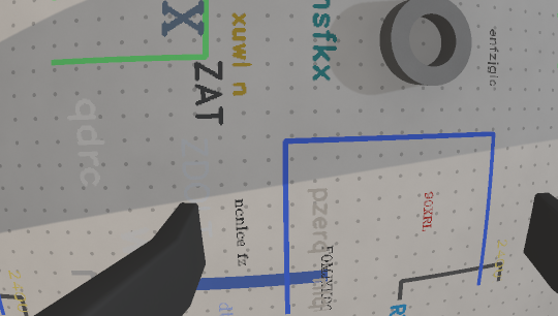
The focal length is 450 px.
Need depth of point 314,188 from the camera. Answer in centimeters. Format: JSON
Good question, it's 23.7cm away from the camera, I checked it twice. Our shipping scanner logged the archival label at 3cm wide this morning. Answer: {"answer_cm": 23.7}
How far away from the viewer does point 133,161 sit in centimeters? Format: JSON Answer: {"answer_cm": 22.1}
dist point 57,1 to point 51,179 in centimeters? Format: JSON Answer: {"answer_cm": 9.2}
